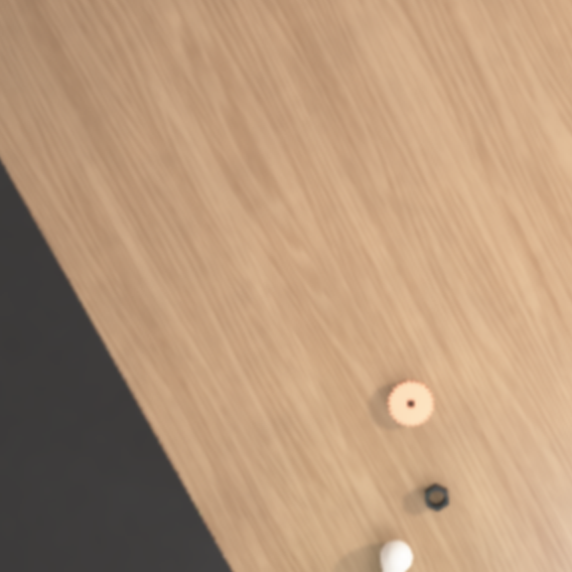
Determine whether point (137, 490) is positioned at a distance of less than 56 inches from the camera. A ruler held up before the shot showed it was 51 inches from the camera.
Yes
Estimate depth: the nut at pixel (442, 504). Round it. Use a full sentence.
The scene depth at the nut at pixel (442, 504) is 15 inches.
